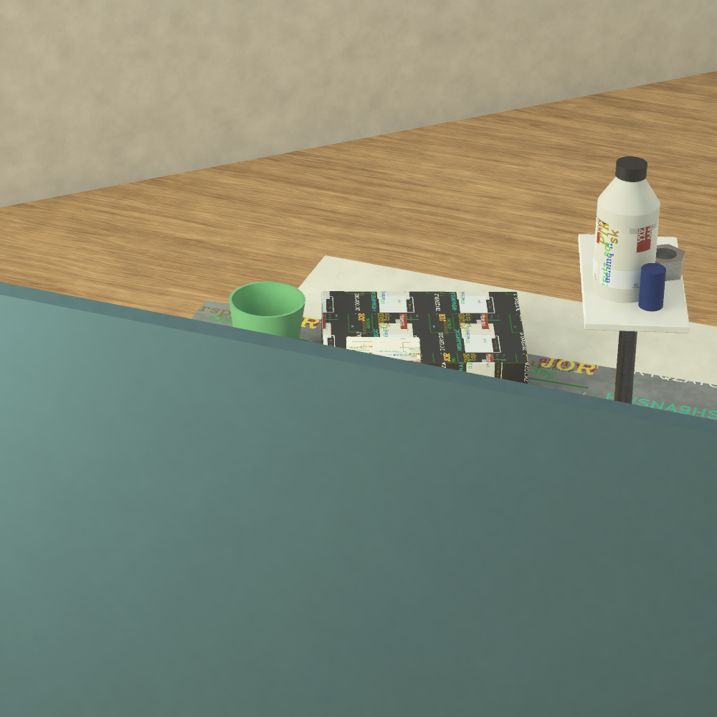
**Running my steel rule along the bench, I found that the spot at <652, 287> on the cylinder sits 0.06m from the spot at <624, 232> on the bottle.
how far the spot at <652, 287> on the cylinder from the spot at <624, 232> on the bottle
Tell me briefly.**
0.06m

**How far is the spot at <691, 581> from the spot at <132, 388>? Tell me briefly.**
0.49m

